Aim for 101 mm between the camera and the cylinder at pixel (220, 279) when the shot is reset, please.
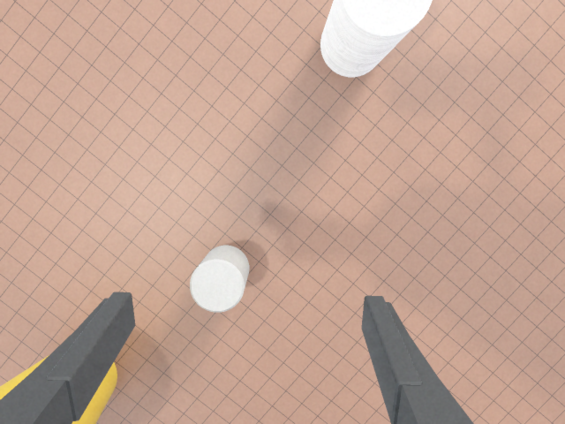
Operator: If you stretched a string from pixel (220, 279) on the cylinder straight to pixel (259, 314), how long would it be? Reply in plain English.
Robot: Looks like 60 mm.
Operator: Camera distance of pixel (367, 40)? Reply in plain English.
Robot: About 182 mm from the camera.
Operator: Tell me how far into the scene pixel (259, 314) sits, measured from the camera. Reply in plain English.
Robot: Estimated at 272 mm.
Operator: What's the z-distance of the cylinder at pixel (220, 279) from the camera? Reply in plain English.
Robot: It's about 225 mm away.
